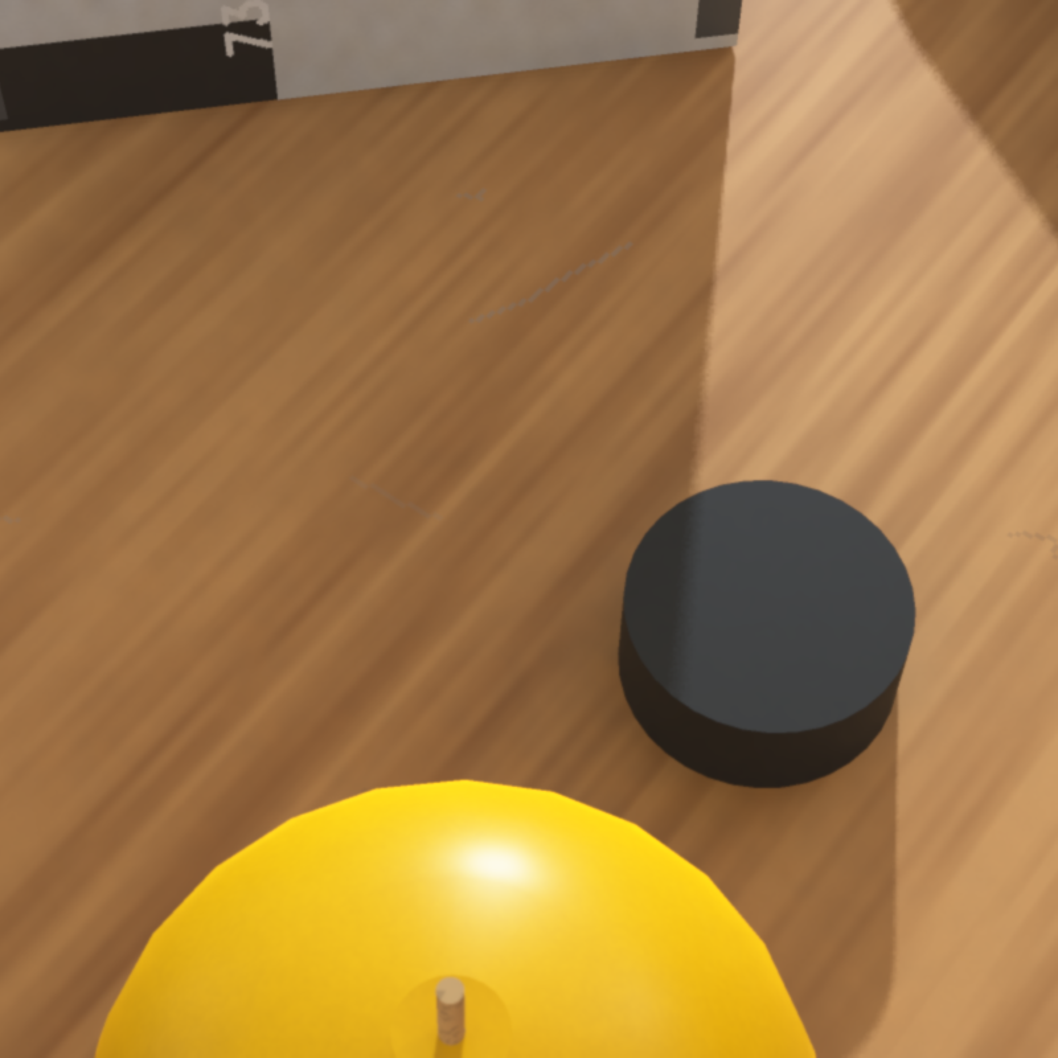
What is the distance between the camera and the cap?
About 0.311 metres from the camera.
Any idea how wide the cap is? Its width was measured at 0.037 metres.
It's 0.037 metres.
